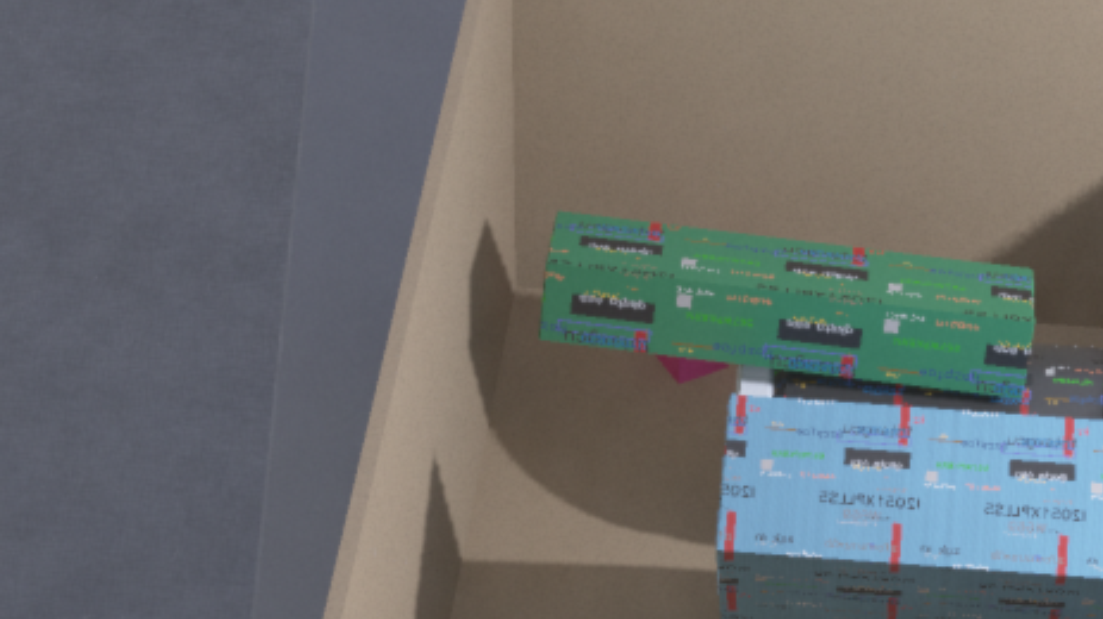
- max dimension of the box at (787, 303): 0.19 m.
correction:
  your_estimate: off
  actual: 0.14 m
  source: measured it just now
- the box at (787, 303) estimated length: 0.14 m.
